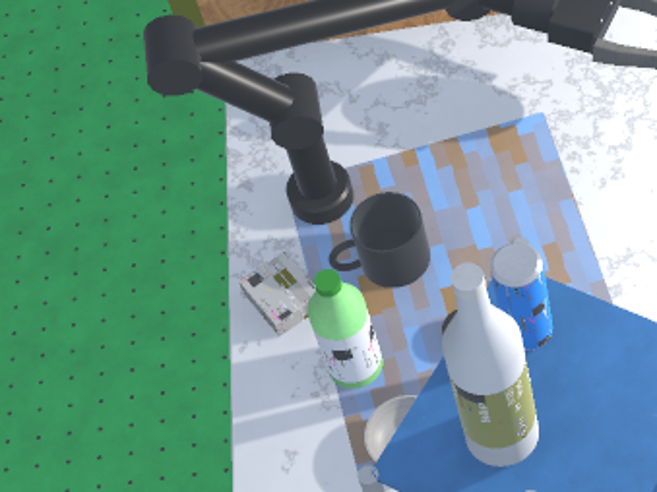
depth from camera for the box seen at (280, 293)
2.31 m
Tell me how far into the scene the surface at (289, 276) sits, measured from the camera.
2.32 m
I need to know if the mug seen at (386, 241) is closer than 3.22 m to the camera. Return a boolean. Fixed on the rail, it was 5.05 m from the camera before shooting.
false
